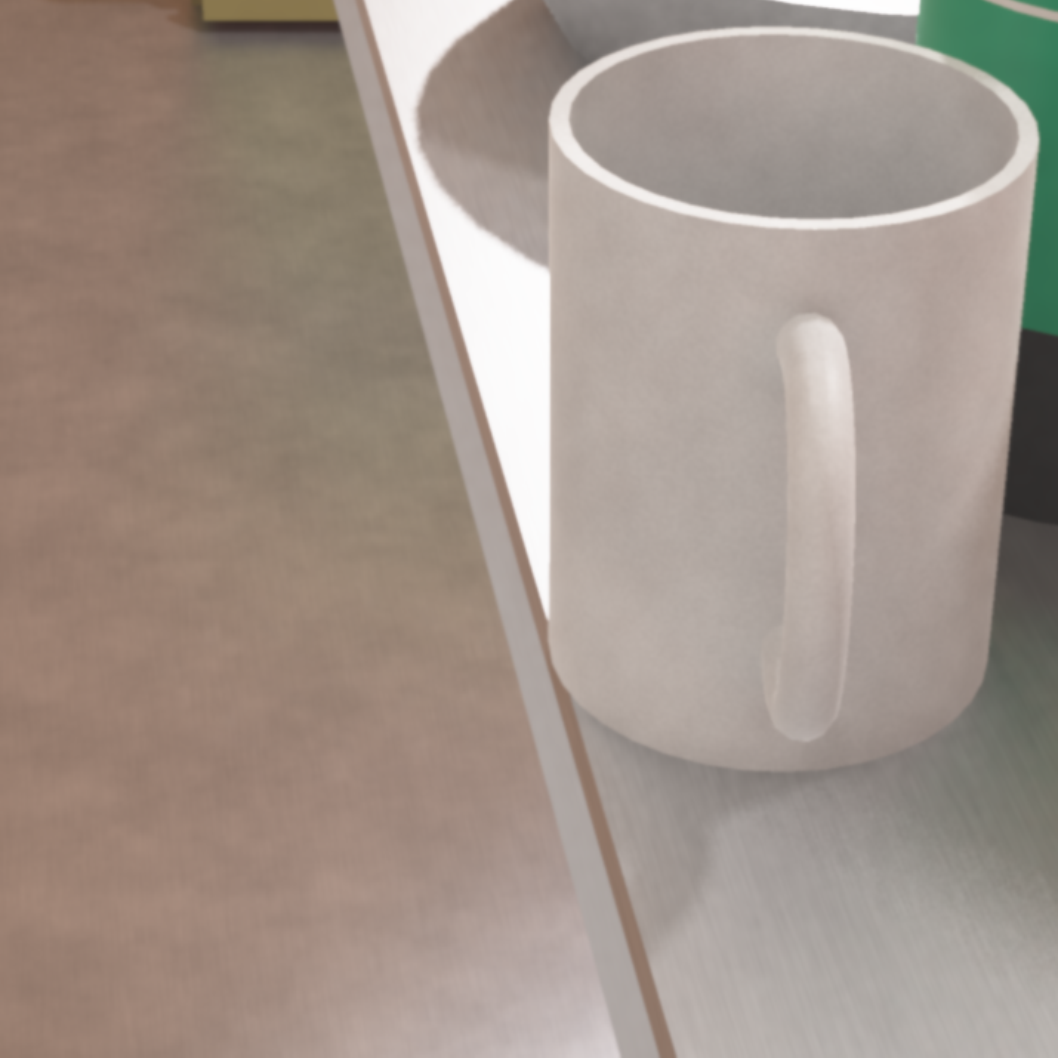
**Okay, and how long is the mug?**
4.9 inches.

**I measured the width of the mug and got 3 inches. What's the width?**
3 inches.

